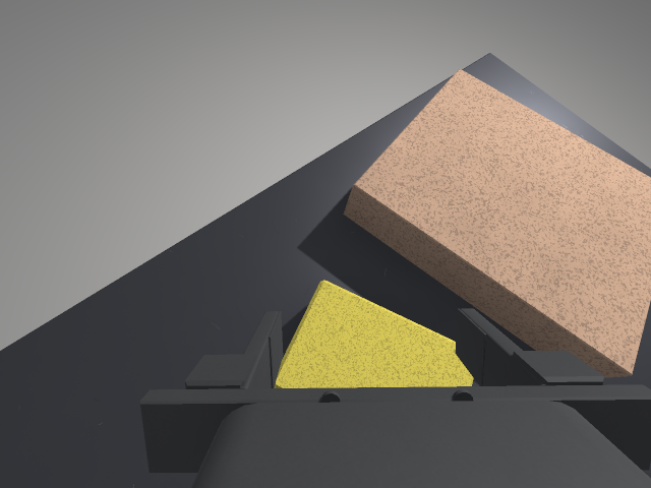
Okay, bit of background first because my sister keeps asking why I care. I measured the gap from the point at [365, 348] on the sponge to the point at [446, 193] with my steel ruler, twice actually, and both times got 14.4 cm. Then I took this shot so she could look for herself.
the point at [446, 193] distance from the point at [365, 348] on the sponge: 14.4 cm.
